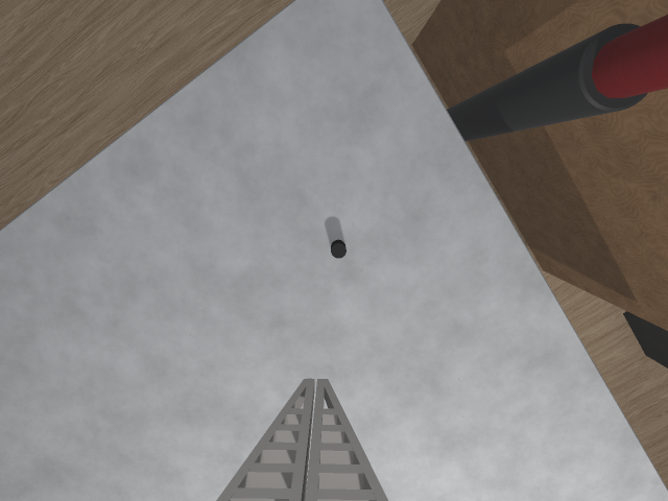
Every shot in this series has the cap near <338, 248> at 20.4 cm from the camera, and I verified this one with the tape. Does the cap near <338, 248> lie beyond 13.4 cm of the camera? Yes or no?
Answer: yes
